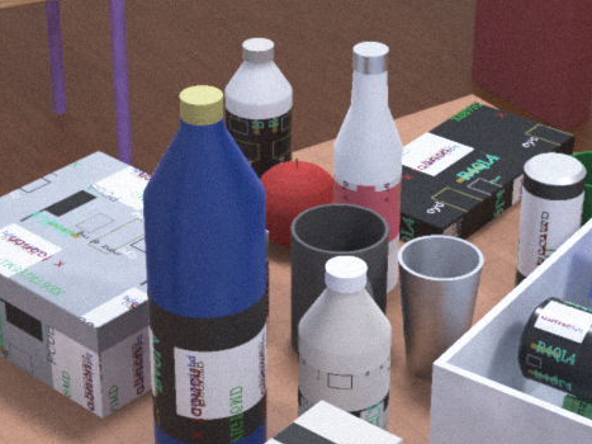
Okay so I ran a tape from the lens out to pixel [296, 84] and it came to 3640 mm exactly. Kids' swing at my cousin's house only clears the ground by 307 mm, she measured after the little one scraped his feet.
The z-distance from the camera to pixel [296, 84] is 3640 mm.
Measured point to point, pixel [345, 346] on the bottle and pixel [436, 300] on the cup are 153 mm apart.
